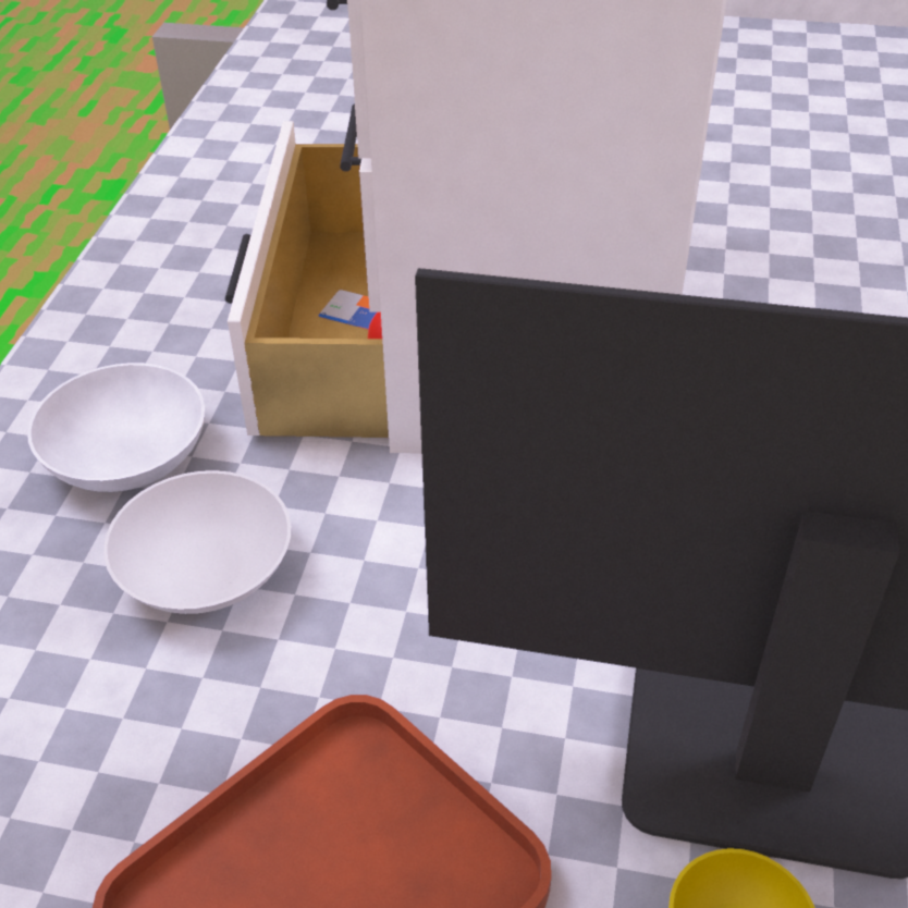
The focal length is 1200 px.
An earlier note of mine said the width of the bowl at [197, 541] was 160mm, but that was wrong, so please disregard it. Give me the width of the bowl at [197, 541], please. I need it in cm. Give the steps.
Depth ≈ 107.1 cm
Edges: (107, 568), (289, 516)
Apparent size = sqrt((289 - 107)^2 + (568 - 516)^2) = 189 px
True size = depth * apparent size / focal length = 107.1 * 189 / 1200 = 16.9 cm
